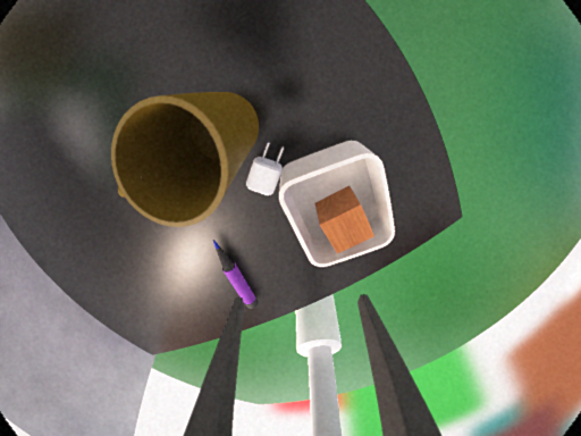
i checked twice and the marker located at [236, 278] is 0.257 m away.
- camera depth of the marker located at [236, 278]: 0.257 m
